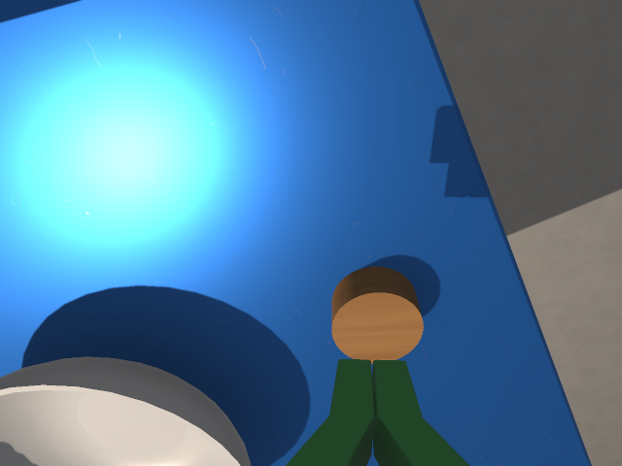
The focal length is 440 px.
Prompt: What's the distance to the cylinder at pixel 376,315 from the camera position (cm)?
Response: About 20 centimeters

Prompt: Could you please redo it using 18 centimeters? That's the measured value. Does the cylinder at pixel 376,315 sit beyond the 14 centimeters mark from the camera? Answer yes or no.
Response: Yes

